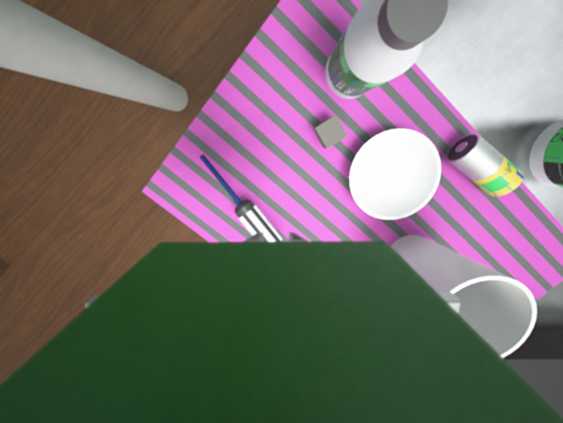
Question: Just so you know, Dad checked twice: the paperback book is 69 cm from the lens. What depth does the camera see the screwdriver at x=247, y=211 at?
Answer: 26.2 cm

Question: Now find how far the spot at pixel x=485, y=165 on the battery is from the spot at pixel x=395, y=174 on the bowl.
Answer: 7.7 cm

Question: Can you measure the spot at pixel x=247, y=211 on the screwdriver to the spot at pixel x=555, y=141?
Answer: 30.5 cm

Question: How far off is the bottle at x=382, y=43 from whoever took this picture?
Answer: 14.5 cm

